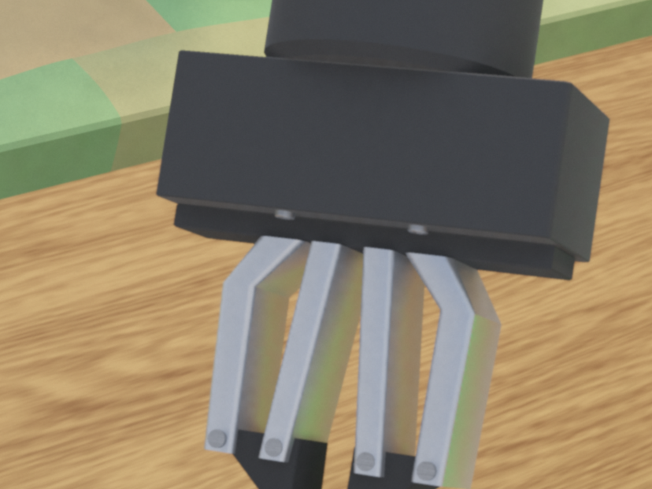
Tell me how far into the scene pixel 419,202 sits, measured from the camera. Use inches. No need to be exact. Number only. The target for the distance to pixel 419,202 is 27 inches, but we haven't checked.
19

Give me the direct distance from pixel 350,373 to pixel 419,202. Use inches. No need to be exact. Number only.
63

